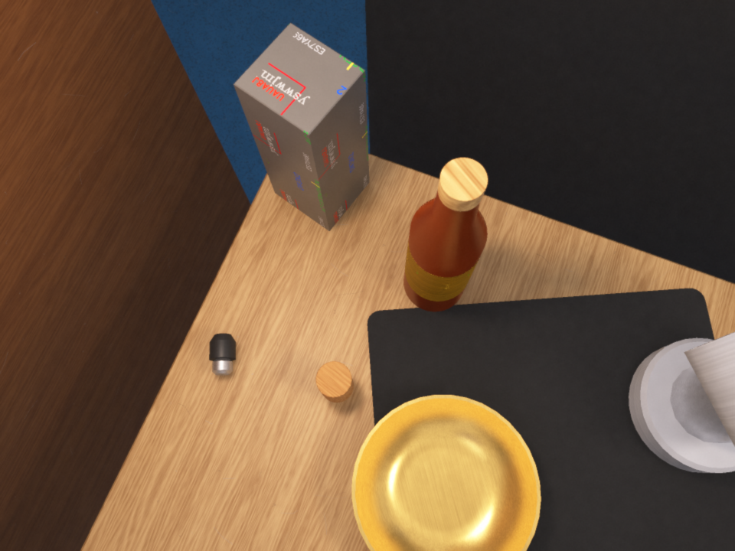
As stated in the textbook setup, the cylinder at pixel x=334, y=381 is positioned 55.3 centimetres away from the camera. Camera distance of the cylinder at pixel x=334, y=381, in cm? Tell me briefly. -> From what you told me, 55.3 centimetres.
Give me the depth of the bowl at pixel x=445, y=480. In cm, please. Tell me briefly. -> 56.6 centimetres.
